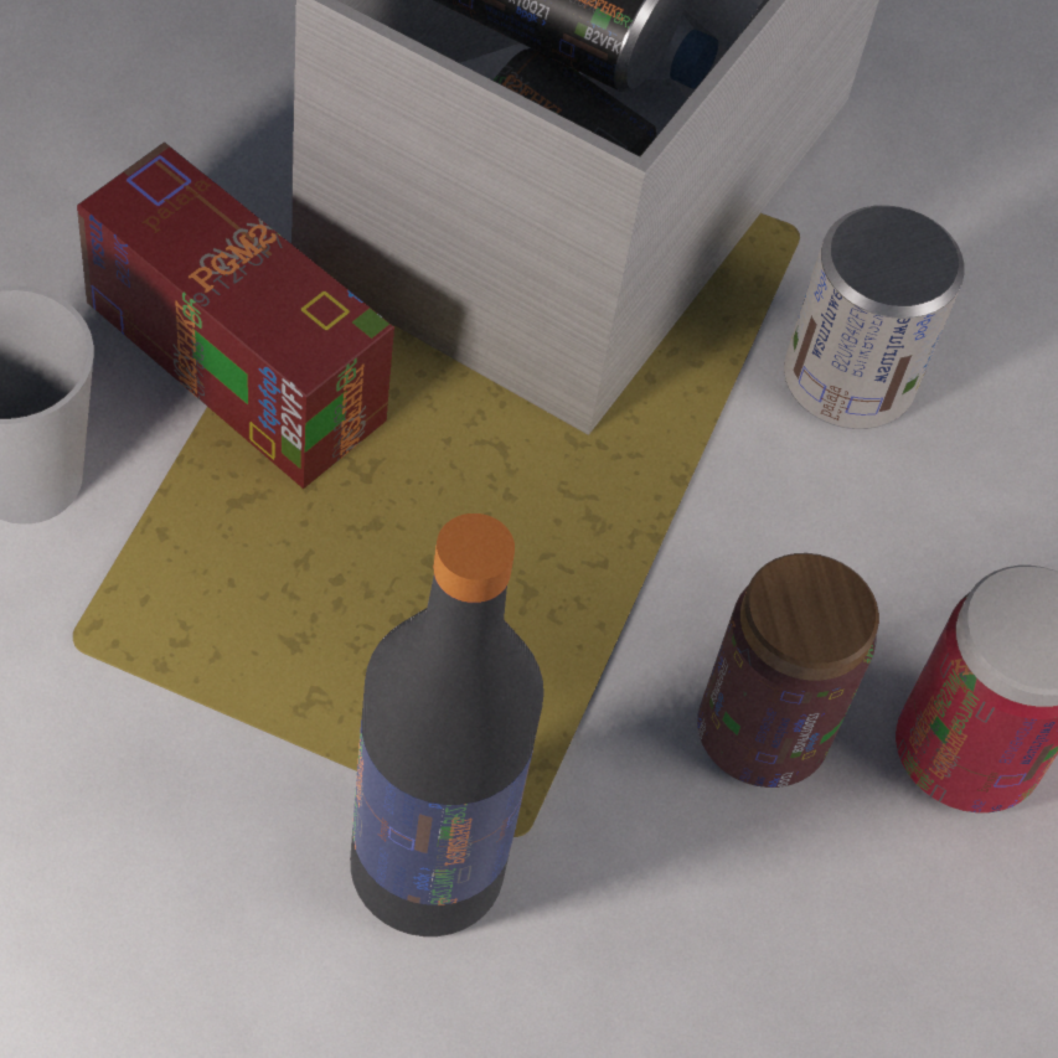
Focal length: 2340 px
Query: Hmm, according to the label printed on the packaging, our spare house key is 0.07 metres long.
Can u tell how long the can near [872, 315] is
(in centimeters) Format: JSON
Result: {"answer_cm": 12.4}
